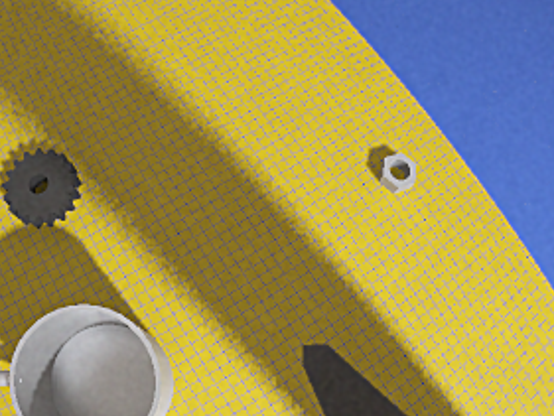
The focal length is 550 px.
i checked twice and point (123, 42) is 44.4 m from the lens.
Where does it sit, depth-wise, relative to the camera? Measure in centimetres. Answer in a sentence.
It looks closer to 44.4 centimeters, so I'd double-check that 44.4 m.

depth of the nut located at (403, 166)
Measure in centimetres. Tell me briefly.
Depth: 42.2 centimeters.

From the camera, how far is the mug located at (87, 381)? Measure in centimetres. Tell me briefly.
Depth: 35.1 centimeters.

